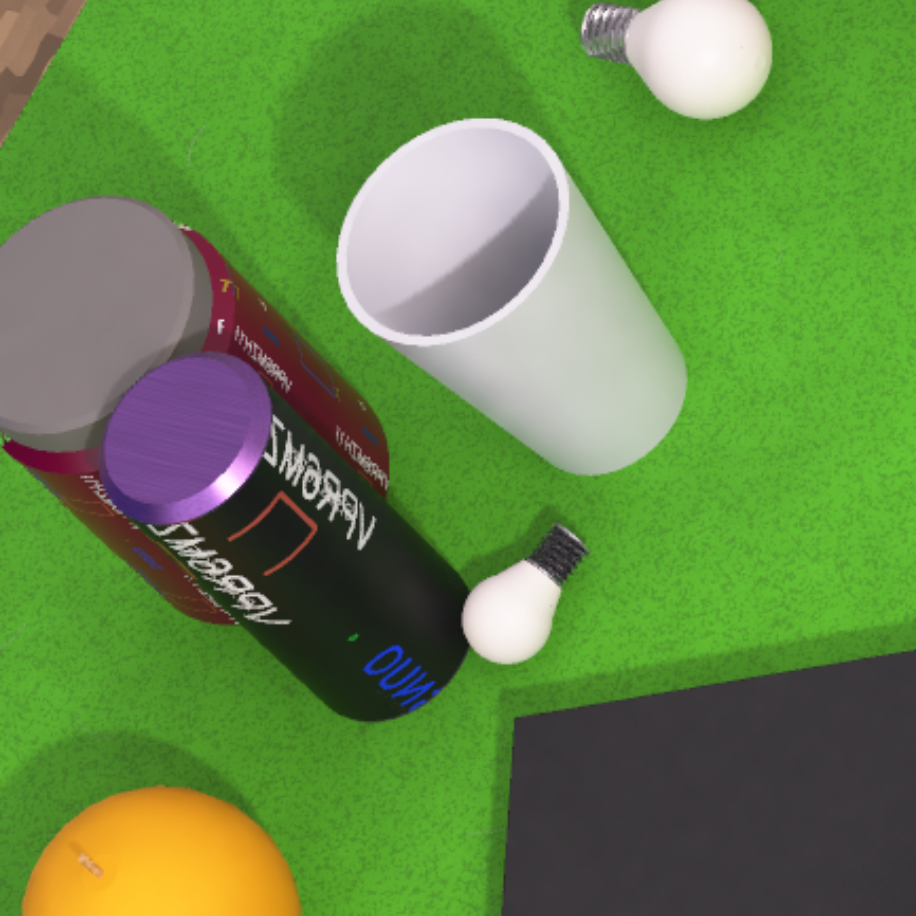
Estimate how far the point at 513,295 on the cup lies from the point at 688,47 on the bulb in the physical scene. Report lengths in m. 0.09 meters
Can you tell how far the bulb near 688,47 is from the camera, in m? 2.39 meters
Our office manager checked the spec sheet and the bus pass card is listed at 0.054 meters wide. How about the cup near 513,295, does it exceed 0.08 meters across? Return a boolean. false
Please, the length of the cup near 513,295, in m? 0.11 meters
